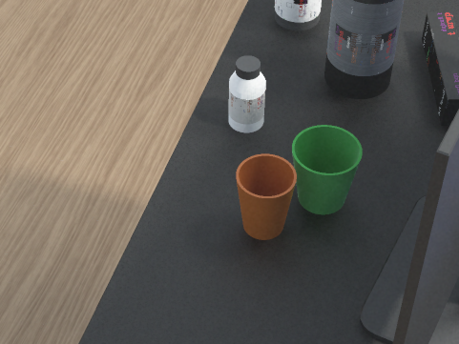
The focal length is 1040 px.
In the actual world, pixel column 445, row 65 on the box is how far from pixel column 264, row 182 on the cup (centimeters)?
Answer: 31.3
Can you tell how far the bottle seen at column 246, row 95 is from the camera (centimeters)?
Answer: 125.8
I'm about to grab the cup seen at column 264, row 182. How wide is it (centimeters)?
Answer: 6
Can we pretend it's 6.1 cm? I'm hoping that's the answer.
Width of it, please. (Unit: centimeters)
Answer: 6
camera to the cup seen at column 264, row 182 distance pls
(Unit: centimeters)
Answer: 118.6
